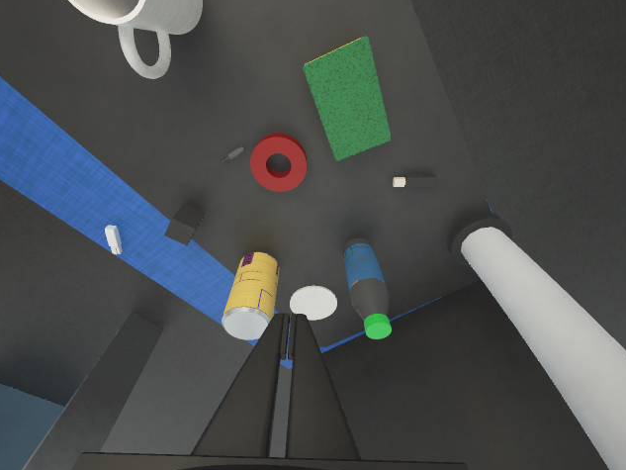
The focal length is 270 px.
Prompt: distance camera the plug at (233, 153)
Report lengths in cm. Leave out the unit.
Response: 34.2

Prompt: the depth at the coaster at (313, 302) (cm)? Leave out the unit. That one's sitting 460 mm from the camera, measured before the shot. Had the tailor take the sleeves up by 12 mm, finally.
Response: 46

